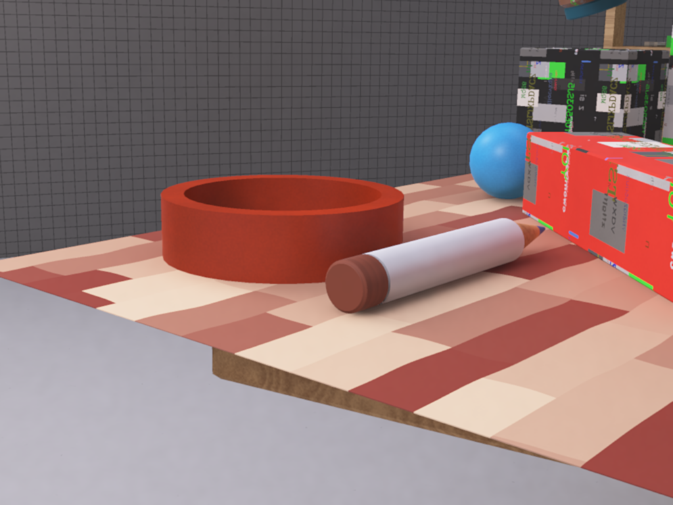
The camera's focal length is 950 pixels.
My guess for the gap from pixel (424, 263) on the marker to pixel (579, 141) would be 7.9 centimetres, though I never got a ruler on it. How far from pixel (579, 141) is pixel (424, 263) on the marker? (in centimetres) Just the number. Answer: 14.1
